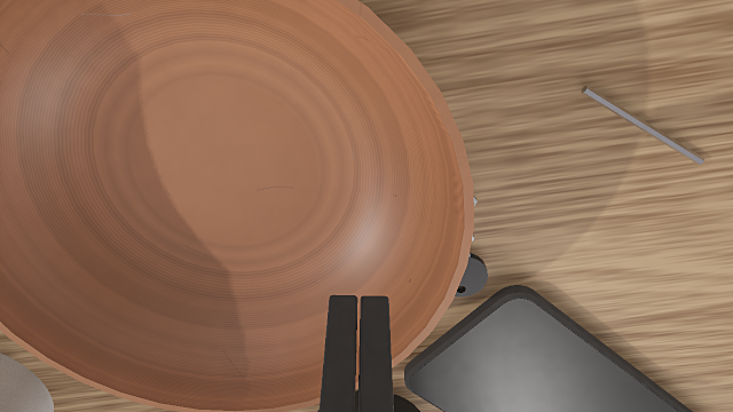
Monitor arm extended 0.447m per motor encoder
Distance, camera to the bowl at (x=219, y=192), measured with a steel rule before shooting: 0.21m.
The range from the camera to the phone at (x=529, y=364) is 0.248m.
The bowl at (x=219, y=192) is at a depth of 0.21m.
